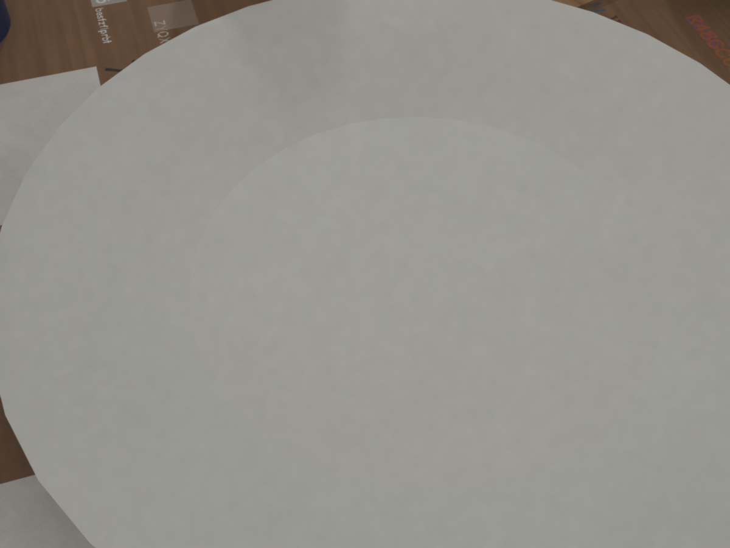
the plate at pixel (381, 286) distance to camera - 0.298 m
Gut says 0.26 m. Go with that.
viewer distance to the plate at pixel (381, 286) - 0.298 m
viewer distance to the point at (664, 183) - 0.32 m
